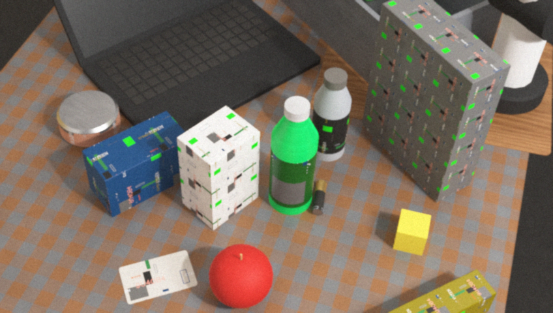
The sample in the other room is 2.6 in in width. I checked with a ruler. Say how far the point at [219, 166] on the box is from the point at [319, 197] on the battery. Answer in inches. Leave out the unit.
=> 6.6
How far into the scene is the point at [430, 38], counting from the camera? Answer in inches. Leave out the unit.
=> 37
